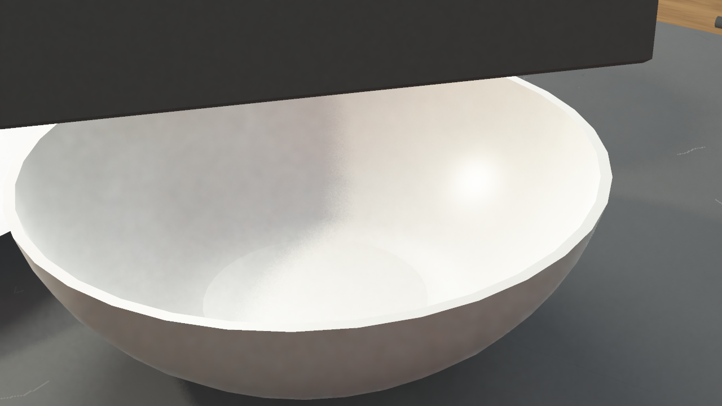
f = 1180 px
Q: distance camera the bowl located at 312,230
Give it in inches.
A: 14.7 inches
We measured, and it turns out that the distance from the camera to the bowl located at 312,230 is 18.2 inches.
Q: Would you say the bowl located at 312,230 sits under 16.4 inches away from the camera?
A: nope
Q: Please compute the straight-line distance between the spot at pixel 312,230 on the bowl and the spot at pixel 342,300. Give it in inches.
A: 1.9 inches
